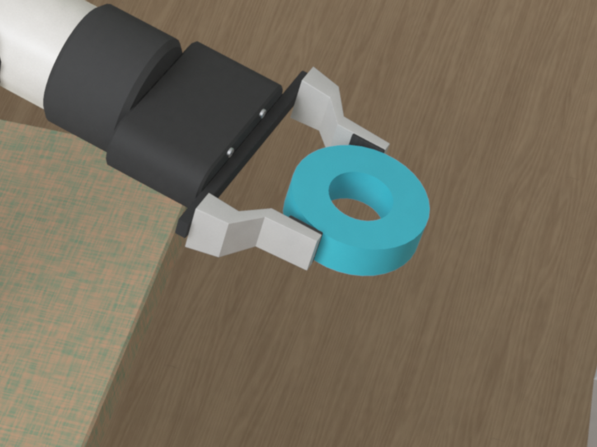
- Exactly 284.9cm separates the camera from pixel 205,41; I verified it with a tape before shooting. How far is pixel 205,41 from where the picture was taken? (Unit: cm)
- 284.9 cm.
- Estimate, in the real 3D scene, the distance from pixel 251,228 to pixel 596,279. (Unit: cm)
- 161.6 cm
